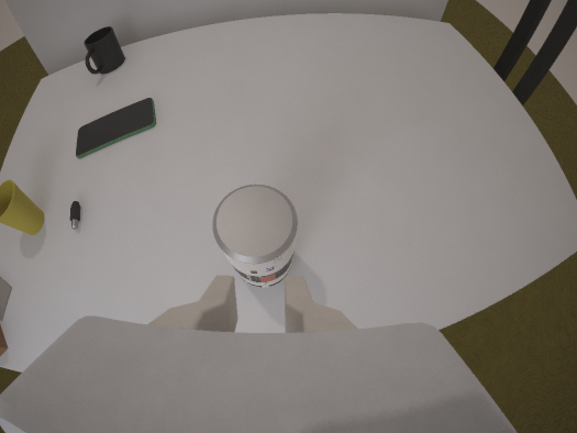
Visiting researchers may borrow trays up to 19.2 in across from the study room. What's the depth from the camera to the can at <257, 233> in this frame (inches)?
8.1
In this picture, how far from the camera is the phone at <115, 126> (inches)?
15.4
